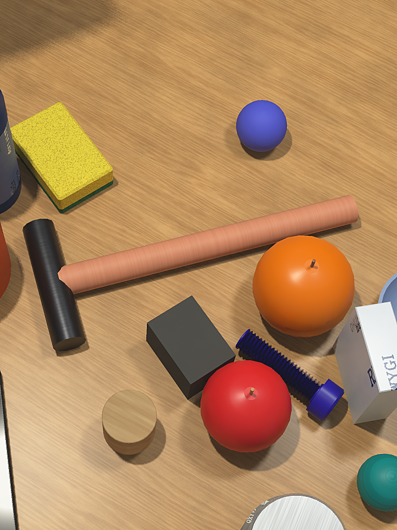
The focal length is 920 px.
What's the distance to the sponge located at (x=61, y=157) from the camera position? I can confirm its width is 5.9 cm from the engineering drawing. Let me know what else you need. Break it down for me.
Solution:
Actual size ≈ 5.9 cm (as stated)
Endpoints: (33, 176), (87, 136)
Size in the image = √((87 − 33)² + (176 − 136)²) = 67 px
Distance = focal length × actual size / size in the image = 920 × 5.9 / 67 = 81.0 cm
